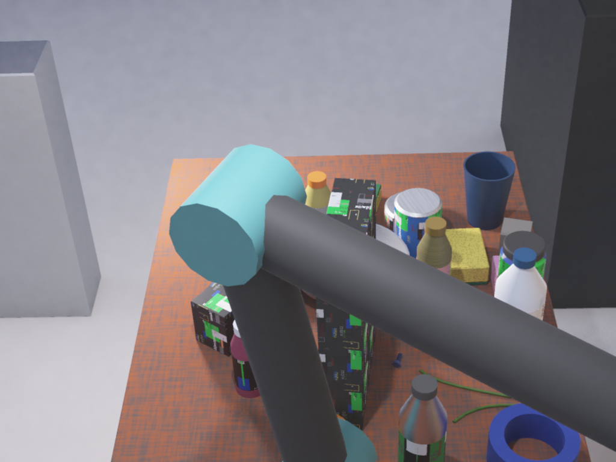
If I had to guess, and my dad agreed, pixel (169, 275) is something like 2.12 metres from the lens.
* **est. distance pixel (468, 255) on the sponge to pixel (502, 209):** 0.13 metres
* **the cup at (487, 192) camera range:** 1.65 metres
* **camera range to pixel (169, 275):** 1.65 metres
